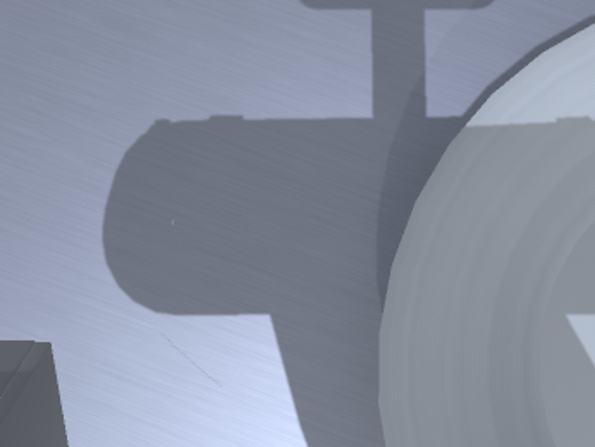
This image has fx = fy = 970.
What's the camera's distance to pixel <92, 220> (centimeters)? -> The distance between the lens and pixel <92, 220> is 32.4 cm.
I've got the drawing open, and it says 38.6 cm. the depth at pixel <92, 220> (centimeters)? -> The z-distance from the camera to pixel <92, 220> is 38.6 cm.
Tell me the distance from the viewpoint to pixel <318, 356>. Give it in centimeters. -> Measured from the camera, pixel <318, 356> is 37.2 cm away.
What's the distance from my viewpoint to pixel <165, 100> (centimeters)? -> The range from the camera to pixel <165, 100> is 38.7 cm.
